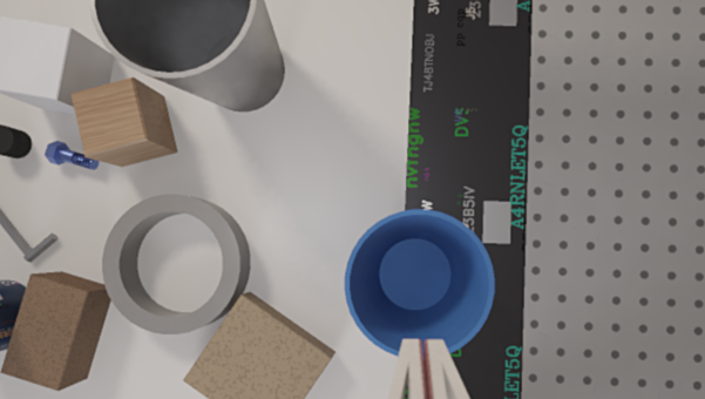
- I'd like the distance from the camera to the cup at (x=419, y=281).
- Roughly 13.8 inches
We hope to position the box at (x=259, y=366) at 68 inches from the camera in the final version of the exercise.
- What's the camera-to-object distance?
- Roughly 13.4 inches
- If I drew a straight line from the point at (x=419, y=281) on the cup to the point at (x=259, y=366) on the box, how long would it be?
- Roughly 5.1 inches
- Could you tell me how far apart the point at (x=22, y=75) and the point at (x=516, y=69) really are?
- Roughly 13.8 inches
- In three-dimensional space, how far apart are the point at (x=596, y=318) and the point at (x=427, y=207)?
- Roughly 32.3 inches
